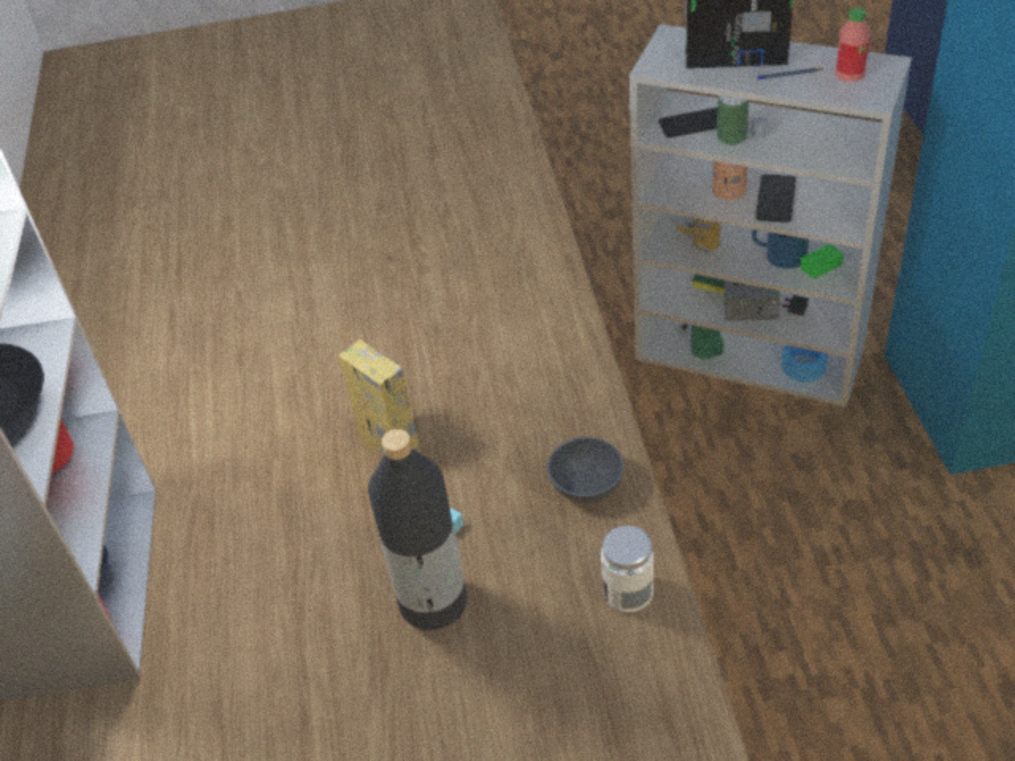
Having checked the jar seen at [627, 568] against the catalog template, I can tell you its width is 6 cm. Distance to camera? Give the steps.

True span ≈ 6.0 cm (from the question)
Endpoints: (601, 569), (652, 569)
Span in the image = 652 - 601 = 51 px
Focal length ≈ 1250 px
Depth = focal length * true span / span in the image = 1250 * 6.0 / 51 = 147.1 cm
